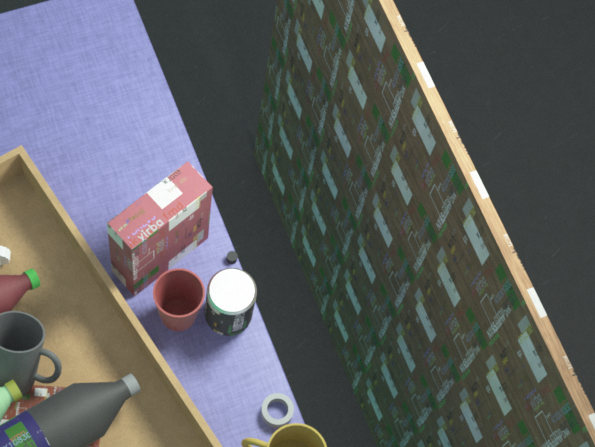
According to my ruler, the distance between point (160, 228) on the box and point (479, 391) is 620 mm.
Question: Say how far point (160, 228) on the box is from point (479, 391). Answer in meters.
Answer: 0.62 meters

